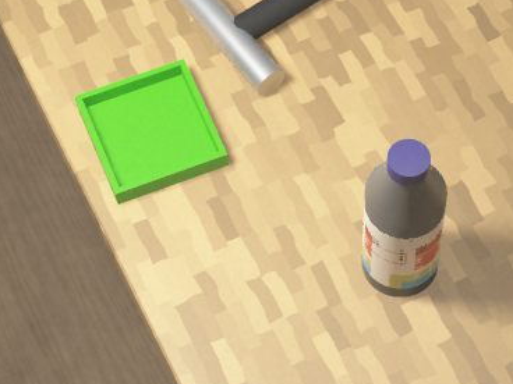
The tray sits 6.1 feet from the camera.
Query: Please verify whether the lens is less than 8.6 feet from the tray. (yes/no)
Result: yes
